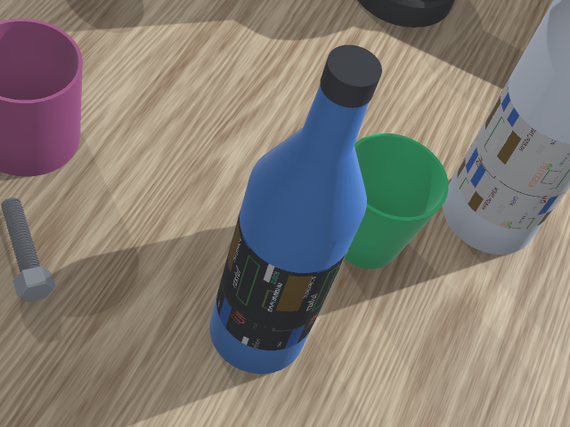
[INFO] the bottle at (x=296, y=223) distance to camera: 57 cm
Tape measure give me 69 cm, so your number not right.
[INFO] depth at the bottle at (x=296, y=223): 69 cm
